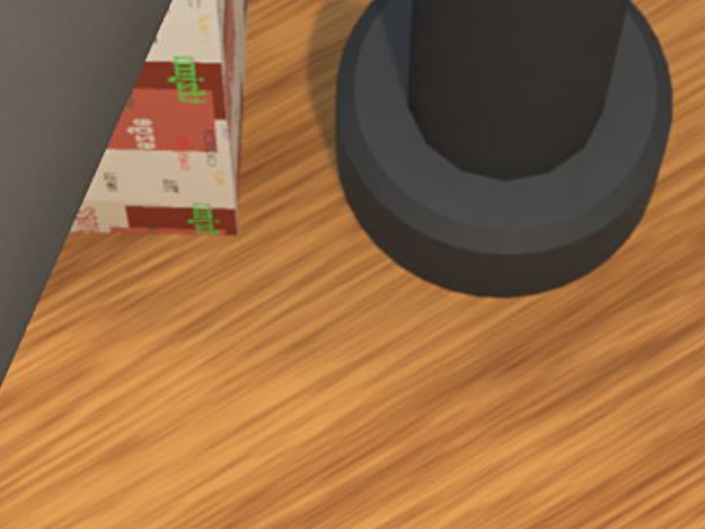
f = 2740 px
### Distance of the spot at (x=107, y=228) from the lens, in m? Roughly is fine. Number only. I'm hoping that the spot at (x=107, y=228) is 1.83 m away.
0.6

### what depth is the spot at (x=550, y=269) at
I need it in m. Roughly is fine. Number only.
0.58

